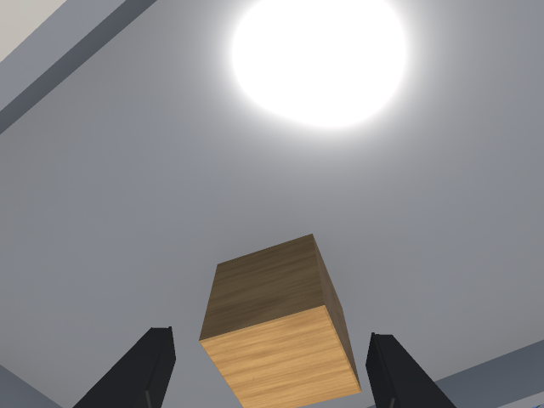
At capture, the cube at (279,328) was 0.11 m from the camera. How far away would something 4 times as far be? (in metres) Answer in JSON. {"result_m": 0.44}
